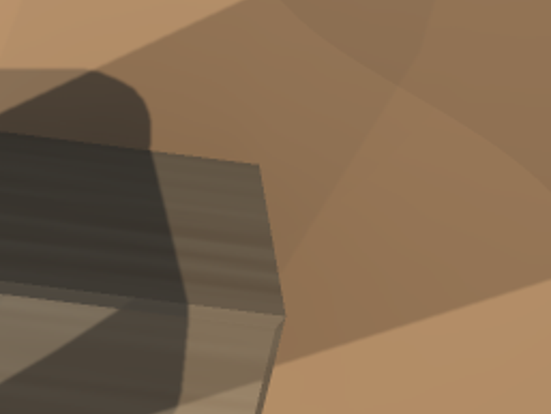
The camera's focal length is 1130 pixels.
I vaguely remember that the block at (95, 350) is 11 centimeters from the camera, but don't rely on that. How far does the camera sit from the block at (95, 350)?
about 11.2 centimeters

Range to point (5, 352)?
about 11.1 centimeters

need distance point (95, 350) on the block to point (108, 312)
about 0.5 centimeters

